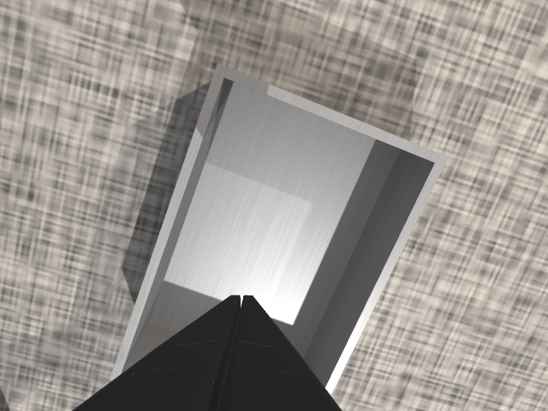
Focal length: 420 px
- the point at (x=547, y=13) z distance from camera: 21 centimetres
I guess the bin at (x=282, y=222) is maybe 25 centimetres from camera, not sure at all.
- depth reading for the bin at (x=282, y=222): 23 centimetres
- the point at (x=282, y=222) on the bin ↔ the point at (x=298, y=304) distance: 5 centimetres
